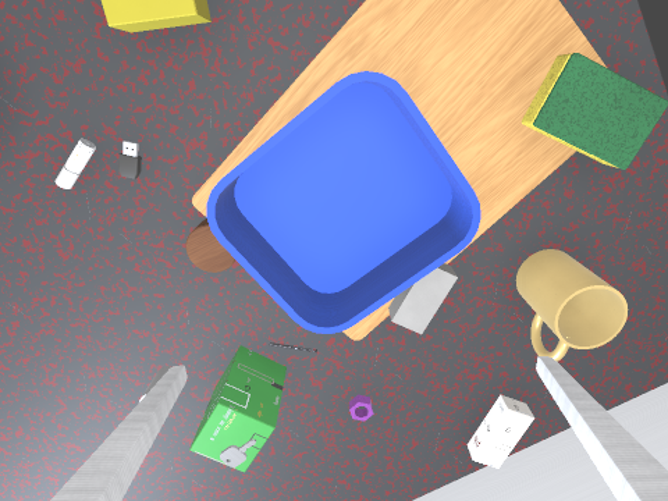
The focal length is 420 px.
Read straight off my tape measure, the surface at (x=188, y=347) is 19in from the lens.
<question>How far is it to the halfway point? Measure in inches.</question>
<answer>9.5in.</answer>
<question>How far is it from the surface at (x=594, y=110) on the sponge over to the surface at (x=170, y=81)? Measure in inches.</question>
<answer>About 14.6in.</answer>
